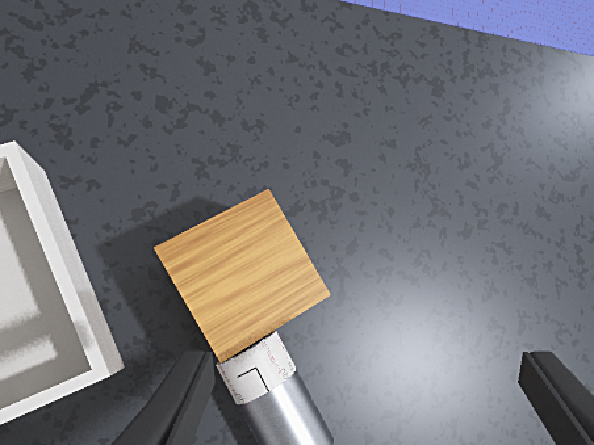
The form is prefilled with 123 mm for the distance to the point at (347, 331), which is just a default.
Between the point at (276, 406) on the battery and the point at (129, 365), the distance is 78 mm.
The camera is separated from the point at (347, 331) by 257 mm.
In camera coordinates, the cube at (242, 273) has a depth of 198 mm.
